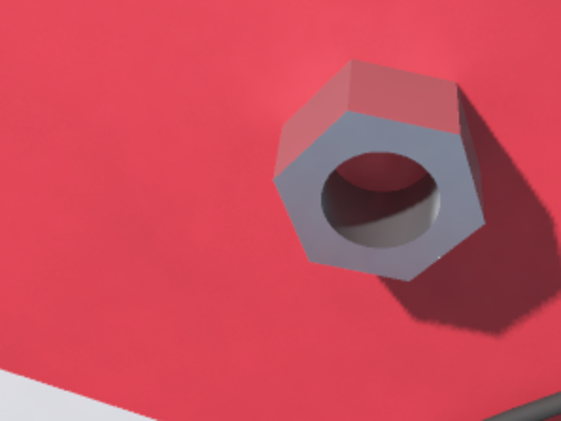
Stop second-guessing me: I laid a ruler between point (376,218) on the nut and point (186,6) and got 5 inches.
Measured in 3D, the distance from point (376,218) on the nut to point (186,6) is 5 inches.
